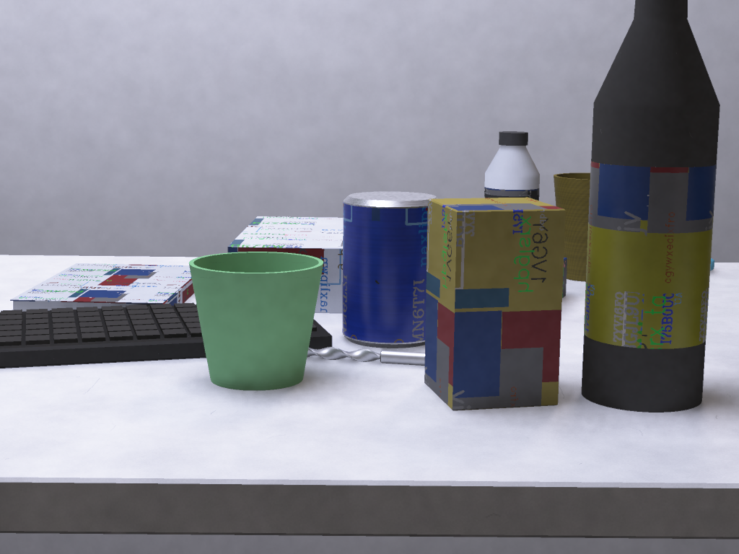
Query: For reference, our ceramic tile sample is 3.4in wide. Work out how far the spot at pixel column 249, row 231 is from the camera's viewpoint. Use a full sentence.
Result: The camera depth at the spot at pixel column 249, row 231 is 43.9in.
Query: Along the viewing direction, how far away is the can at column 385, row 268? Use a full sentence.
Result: Along the camera's viewing axis, the can at column 385, row 268 is 35.2in out.
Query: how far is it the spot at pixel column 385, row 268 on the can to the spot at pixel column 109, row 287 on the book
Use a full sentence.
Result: The 3D distance between the spot at pixel column 385, row 268 on the can and the spot at pixel column 109, row 287 on the book comes to 11.2in.
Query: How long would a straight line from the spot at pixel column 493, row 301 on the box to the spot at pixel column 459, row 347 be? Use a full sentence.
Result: The 3D distance between the spot at pixel column 493, row 301 on the box and the spot at pixel column 459, row 347 comes to 1.4in.
